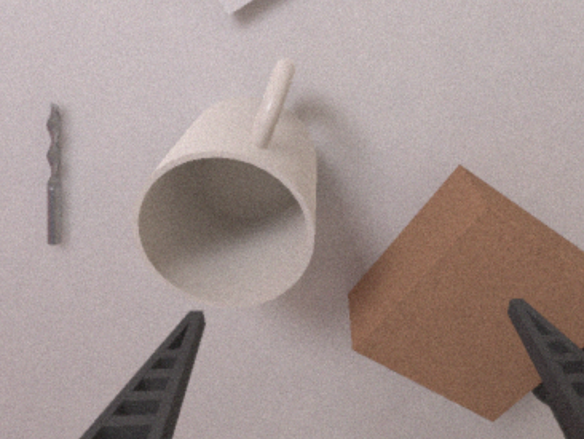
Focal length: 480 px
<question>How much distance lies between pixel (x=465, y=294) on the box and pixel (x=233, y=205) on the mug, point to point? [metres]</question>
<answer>0.161 meters</answer>
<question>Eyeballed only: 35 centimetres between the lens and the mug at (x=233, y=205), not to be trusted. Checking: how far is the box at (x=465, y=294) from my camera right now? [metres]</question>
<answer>0.284 meters</answer>
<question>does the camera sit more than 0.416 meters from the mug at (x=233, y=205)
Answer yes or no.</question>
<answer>No</answer>
